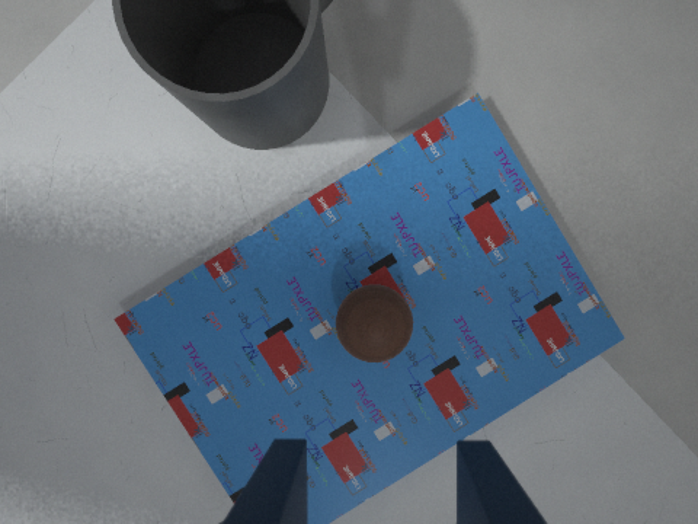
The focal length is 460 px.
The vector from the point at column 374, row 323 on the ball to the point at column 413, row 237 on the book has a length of 6 cm.
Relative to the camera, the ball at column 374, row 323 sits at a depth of 21 cm.
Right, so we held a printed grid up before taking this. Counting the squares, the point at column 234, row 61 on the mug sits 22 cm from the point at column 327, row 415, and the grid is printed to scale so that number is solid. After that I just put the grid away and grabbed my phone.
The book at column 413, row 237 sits 27 cm from the camera.
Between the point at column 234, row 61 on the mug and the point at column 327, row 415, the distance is 22 cm.
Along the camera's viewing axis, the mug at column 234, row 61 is 28 cm out.
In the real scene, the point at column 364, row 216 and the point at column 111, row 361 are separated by 18 cm, point to point.
